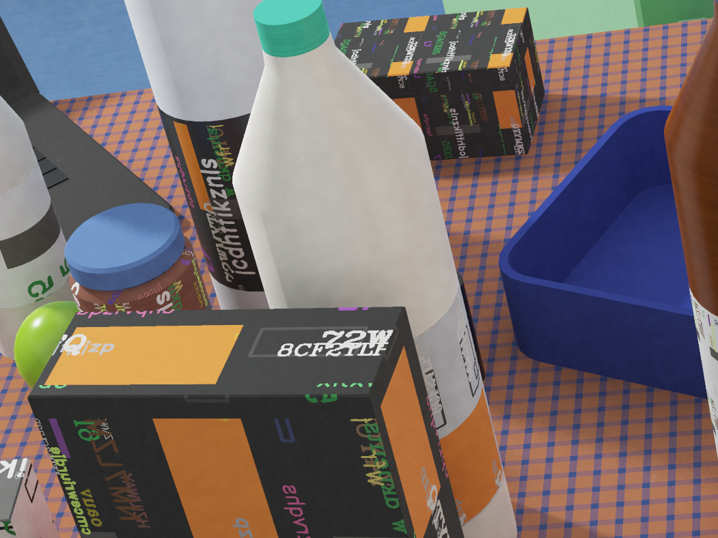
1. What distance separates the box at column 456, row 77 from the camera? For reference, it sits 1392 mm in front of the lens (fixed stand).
1392 mm
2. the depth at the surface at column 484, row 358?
1254 mm
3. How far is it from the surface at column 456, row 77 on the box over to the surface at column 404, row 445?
482 mm
